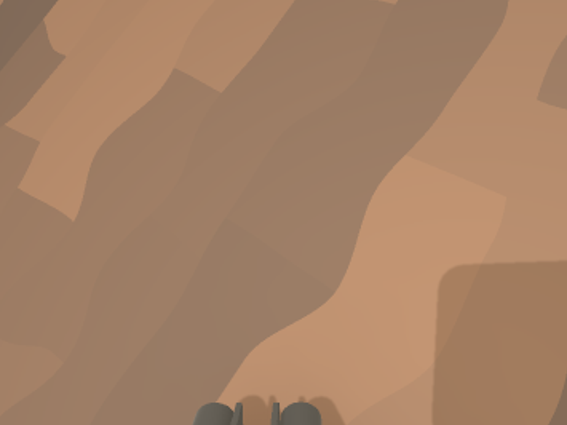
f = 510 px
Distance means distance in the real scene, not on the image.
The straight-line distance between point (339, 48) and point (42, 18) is 5 inches.
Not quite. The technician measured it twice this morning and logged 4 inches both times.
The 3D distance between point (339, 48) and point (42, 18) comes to 4 inches.
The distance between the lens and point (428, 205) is 4 inches.
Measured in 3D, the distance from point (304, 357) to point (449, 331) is 1 inch.
